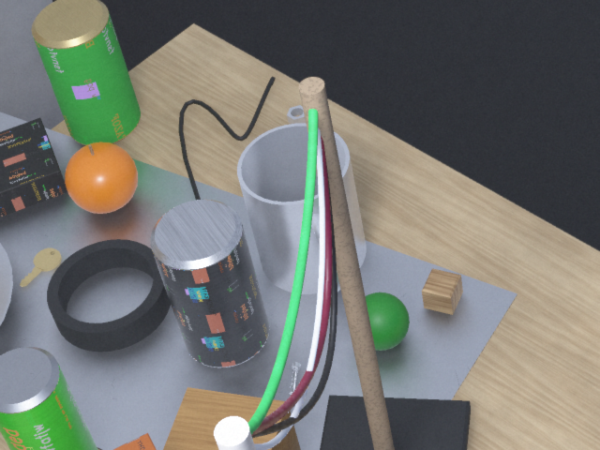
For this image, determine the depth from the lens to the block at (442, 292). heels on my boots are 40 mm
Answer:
1072 mm
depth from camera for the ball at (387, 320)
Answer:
1043 mm
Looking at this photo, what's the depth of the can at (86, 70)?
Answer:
1202 mm
